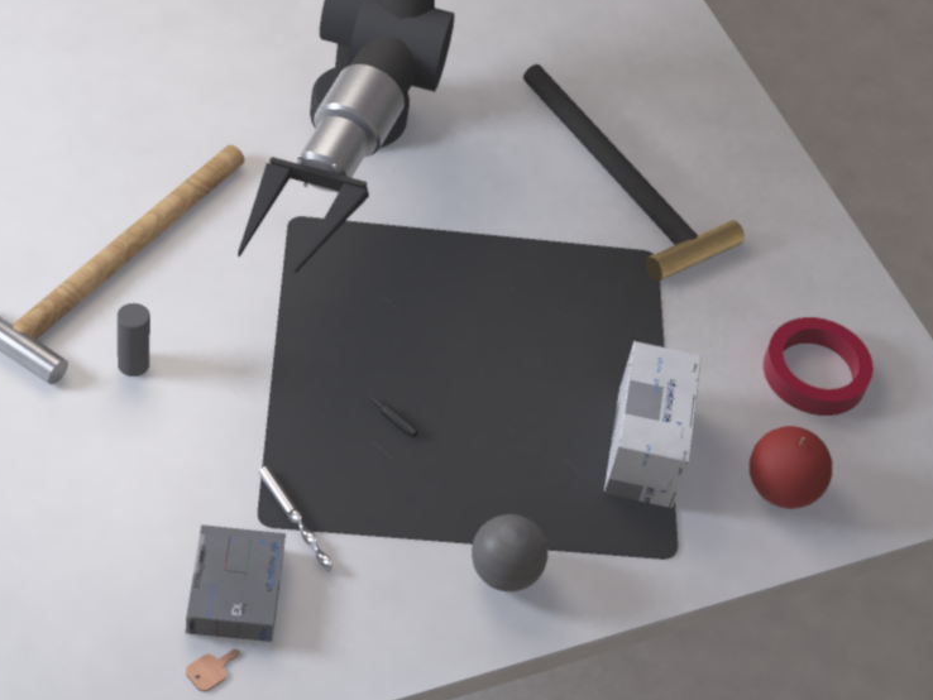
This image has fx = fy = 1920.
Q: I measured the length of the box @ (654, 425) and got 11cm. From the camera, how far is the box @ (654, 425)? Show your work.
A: Physical size ≈ 11.0 cm (given)
Edge pixels: (643, 500), (665, 349)
Size in pixels = √((665 - 643)² + (500 - 349)²) = 153 px
Distance from the camera = focal length × physical size / size in pixels = 1920 × 11.0 / 153 = 138.0 cm
